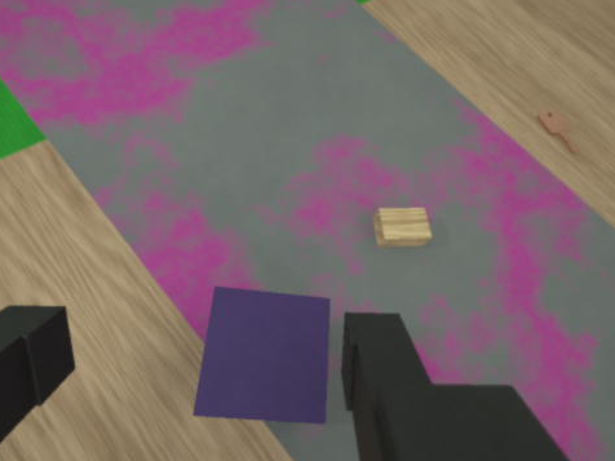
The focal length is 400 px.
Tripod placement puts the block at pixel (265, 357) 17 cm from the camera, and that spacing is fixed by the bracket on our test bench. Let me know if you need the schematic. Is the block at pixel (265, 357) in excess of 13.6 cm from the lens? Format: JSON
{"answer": true}

